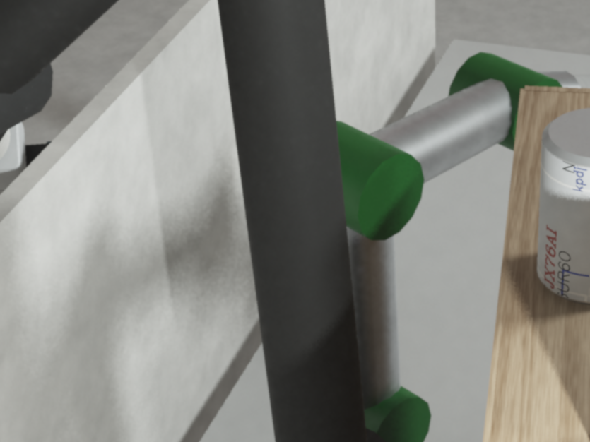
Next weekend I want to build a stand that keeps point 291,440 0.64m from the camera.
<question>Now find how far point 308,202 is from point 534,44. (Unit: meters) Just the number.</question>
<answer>3.12</answer>
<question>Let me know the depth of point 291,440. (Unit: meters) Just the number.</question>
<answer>1.36</answer>
